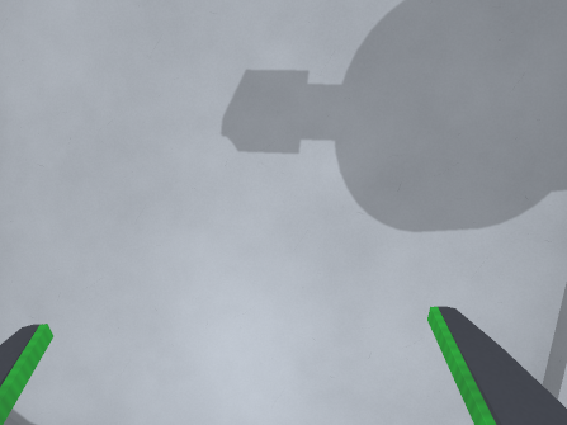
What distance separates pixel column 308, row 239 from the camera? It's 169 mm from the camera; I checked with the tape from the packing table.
169 mm

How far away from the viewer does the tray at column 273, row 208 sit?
170 mm

